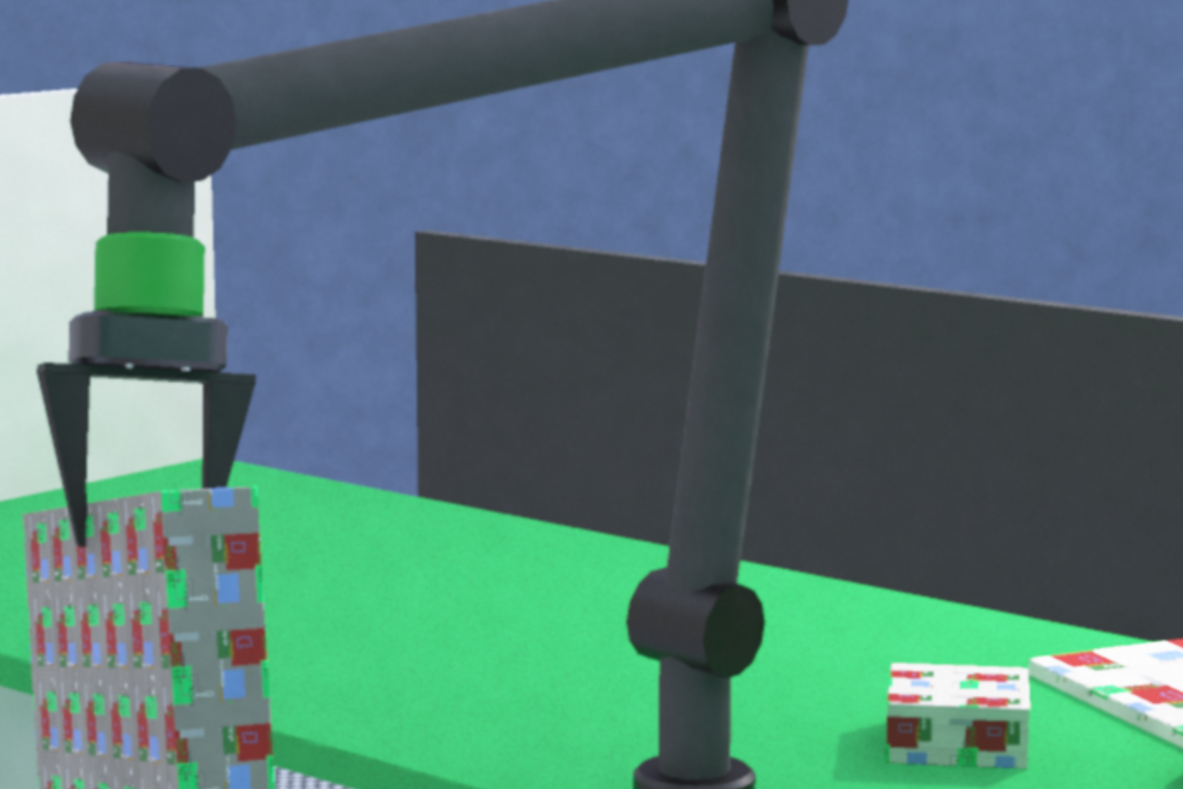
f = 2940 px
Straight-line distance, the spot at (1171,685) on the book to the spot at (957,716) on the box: 26 cm.
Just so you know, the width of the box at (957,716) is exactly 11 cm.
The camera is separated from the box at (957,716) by 233 cm.
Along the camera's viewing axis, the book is 251 cm out.
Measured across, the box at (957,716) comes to 11 cm.
